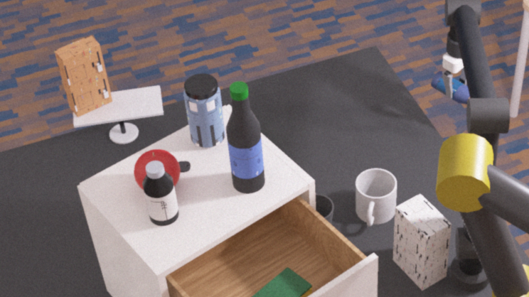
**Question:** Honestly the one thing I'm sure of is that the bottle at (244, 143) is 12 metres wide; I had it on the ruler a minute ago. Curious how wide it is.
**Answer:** Roughly 0.06 metres. The 12 metres figure must have the wrong number or unit.

